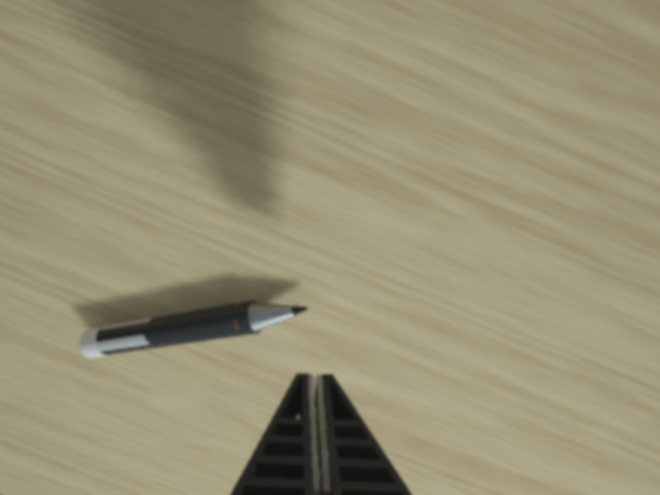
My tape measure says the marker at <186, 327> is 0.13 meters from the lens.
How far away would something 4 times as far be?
0.52 meters.
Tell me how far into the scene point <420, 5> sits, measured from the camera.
0.08 meters.
